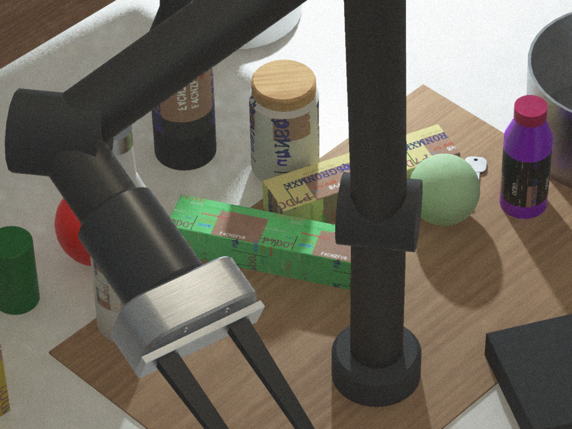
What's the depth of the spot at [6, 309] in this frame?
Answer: about 211 centimetres
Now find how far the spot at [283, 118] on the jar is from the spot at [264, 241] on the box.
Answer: about 12 centimetres
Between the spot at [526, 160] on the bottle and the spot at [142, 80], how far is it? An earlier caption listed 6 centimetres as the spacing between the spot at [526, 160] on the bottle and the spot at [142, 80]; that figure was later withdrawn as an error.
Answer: about 61 centimetres
